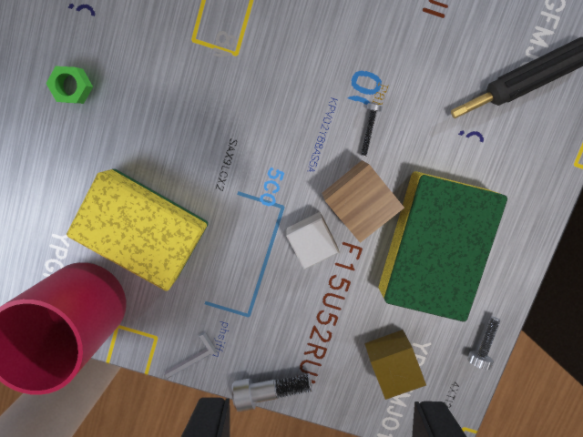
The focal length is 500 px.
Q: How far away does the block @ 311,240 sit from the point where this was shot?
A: Around 37.4 cm
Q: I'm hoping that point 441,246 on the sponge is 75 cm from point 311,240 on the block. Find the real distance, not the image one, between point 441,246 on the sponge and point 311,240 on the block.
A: Around 9.5 cm
